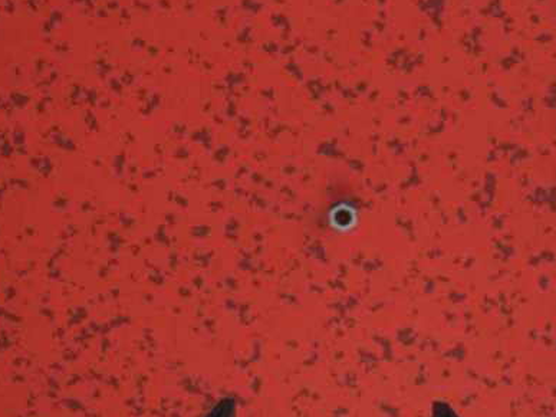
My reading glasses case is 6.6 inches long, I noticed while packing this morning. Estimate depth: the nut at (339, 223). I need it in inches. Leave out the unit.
9.7

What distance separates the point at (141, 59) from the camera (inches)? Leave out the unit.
9.4

